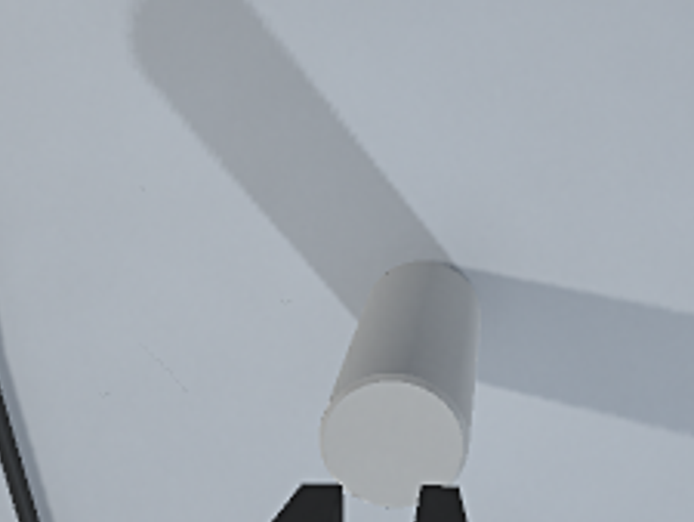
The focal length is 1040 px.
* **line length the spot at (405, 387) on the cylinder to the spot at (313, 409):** 0.093 m
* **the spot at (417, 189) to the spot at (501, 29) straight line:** 0.05 m
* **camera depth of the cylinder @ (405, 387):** 0.226 m
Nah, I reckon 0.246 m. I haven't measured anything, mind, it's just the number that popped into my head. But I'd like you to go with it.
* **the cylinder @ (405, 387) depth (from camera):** 0.226 m
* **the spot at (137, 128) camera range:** 0.294 m
